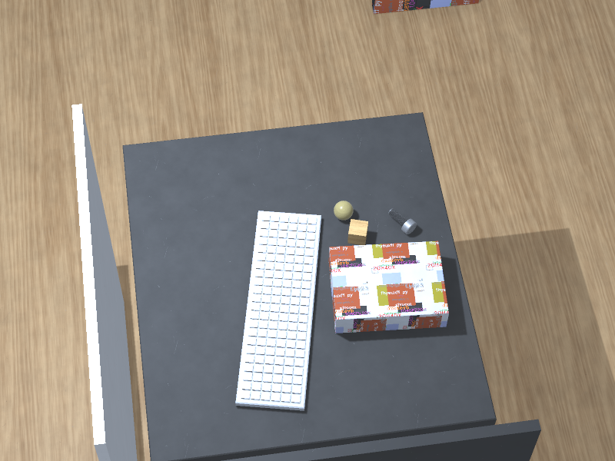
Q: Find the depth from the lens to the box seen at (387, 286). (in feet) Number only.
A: 8.6
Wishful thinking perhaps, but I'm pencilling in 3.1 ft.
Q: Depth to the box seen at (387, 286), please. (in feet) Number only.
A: 8.6
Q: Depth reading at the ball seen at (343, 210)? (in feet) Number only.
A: 8.9
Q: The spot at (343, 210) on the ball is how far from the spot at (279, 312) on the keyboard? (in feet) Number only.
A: 0.9
